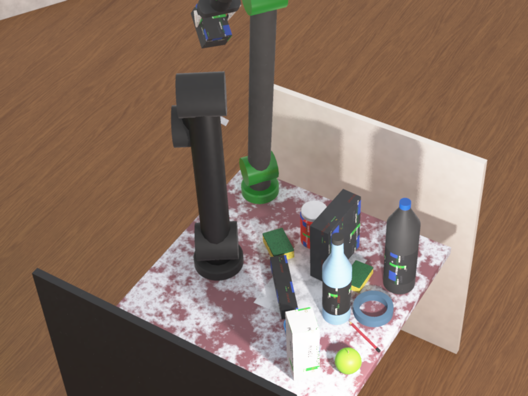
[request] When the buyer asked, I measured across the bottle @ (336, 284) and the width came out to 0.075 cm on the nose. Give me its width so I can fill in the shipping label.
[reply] About 7 cm, going by the photo. Is 0.075 cm a typo?
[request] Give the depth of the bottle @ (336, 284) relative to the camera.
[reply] 269 cm
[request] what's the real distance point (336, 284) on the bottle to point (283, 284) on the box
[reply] 22 cm
